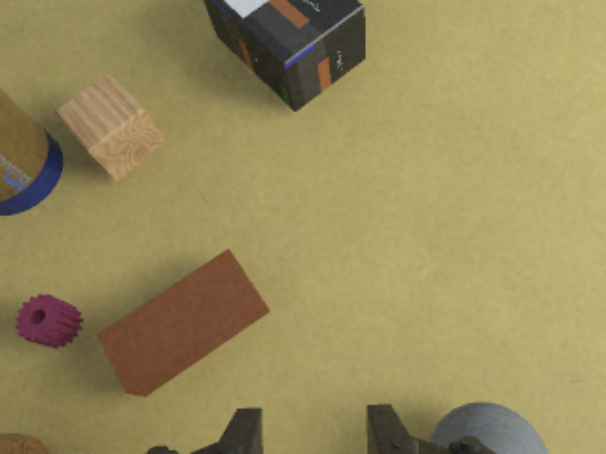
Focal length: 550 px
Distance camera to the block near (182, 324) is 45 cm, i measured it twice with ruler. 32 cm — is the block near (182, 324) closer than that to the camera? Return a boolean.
false
